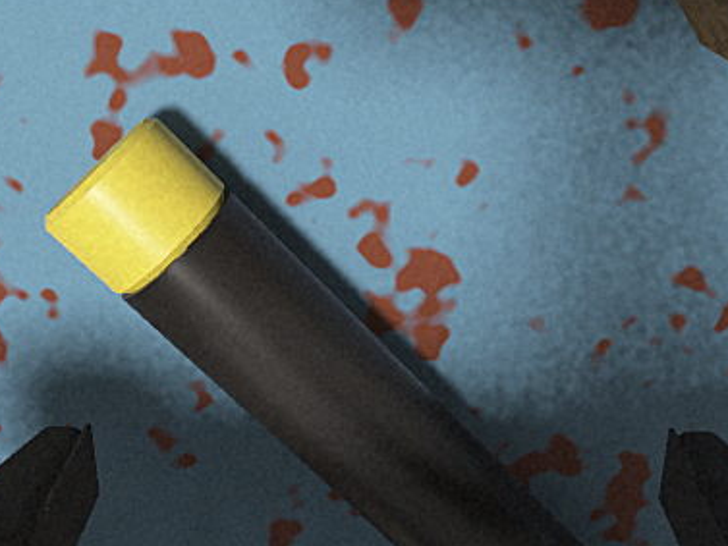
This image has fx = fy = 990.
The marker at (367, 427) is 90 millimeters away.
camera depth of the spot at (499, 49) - 90 millimeters
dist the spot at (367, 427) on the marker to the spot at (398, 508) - 9 millimeters
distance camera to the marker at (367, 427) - 90 millimeters
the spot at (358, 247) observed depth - 97 millimeters
